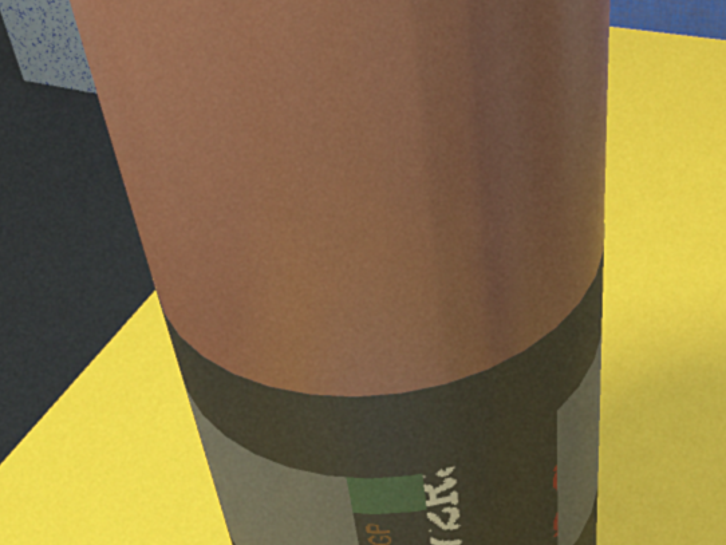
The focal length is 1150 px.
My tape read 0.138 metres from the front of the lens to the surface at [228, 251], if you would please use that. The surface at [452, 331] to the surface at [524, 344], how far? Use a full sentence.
A straight line from the surface at [452, 331] to the surface at [524, 344] would be 0.013 metres long.
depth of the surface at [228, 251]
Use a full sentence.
Seen from the camera, the surface at [228, 251] lies at a depth of 0.138 metres.
